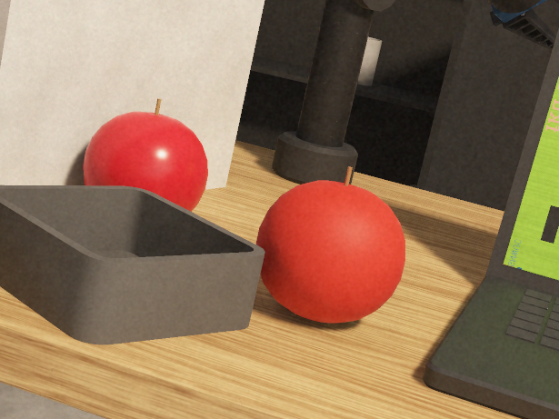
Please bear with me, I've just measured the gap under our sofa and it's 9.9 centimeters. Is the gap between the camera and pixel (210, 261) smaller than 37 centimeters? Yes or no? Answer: no
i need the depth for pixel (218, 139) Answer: 85.3 centimeters
